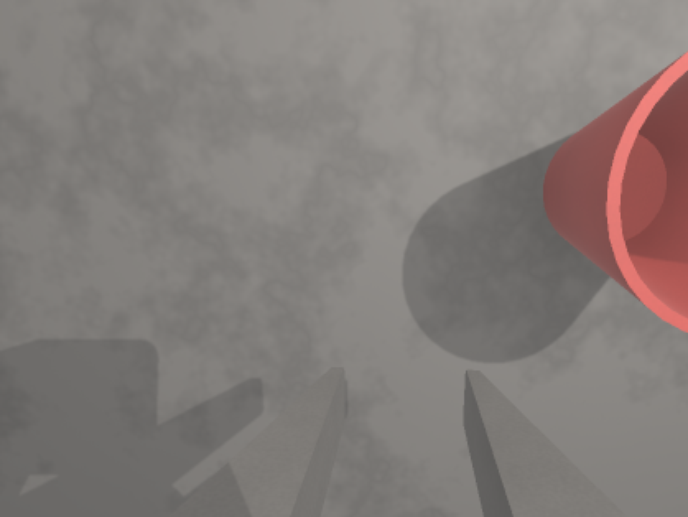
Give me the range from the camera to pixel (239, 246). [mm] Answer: 188 mm.
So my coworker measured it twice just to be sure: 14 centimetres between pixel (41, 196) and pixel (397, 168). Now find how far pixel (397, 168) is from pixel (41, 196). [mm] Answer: 140 mm.
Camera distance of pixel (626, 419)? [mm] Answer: 177 mm.
